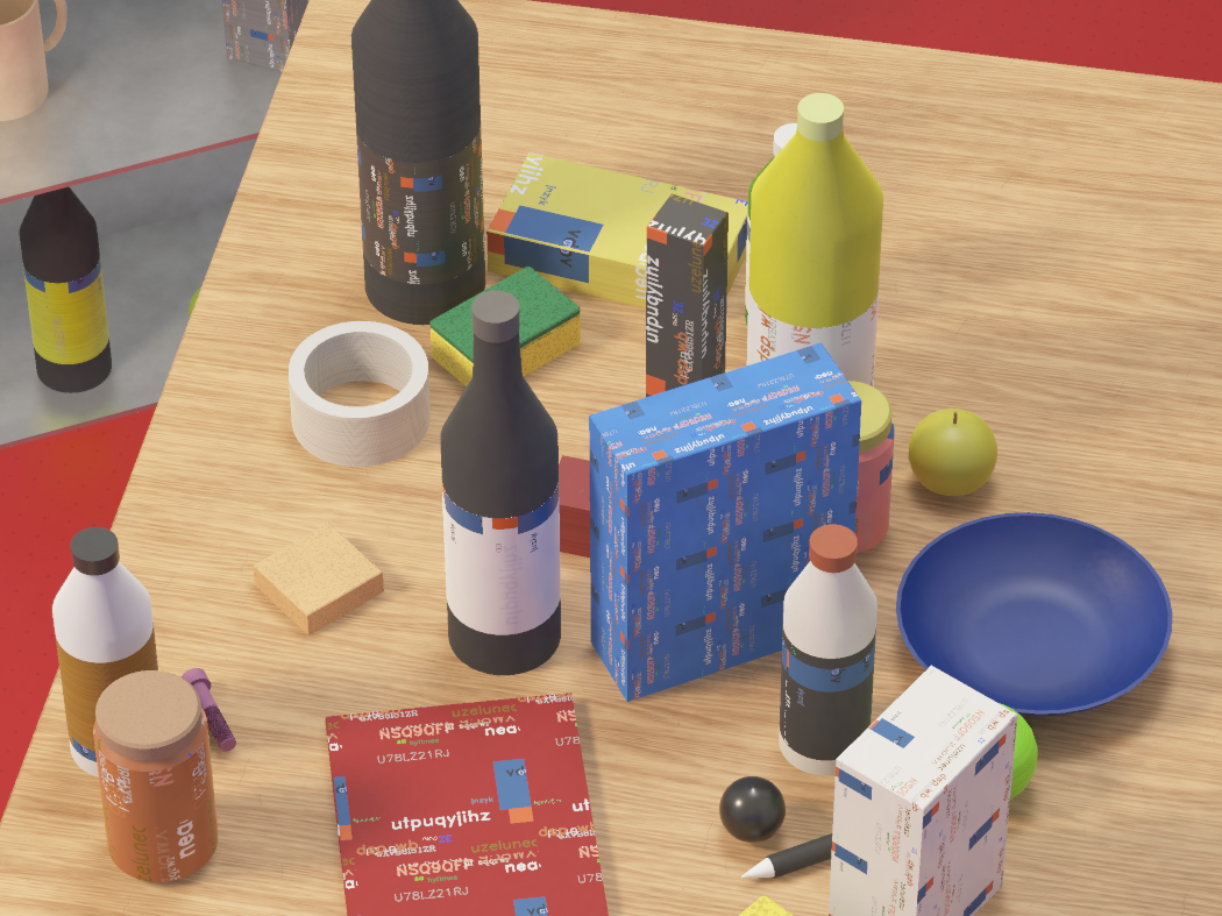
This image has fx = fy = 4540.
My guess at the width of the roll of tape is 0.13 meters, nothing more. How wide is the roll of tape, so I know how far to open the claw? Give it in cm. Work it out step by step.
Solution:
Depth ≈ 314.8 cm
Edge pixels: (290, 396), (429, 391)
Apparent size = √((429 − 290)² + (396 − 391)²) = 139 px
Real size = depth × apparent size ÷ focal length = 314.8 × 139 ÷ 4540 = 9.6 cm
